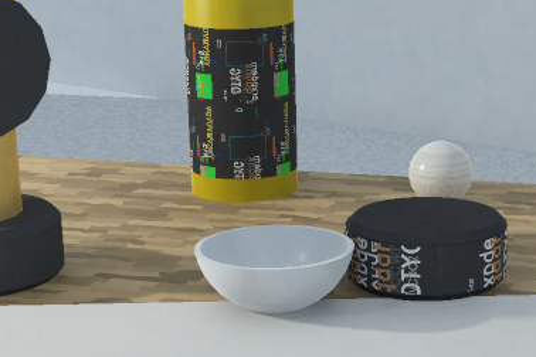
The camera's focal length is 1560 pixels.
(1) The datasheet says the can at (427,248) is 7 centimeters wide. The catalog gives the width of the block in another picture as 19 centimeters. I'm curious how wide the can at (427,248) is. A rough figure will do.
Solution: 7 centimeters
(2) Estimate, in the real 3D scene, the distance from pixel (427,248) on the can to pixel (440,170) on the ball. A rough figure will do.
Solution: 16 centimeters
